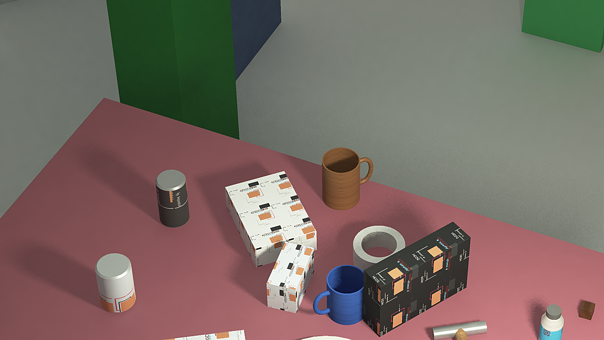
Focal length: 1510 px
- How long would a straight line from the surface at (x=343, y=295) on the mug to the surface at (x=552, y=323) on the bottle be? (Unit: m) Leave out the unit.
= 0.42
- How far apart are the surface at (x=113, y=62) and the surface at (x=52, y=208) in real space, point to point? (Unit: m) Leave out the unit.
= 1.77
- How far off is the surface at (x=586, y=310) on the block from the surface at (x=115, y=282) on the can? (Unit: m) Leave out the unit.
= 0.97
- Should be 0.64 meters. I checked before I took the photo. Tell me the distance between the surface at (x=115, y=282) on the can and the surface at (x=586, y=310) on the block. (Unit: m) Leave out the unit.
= 0.64
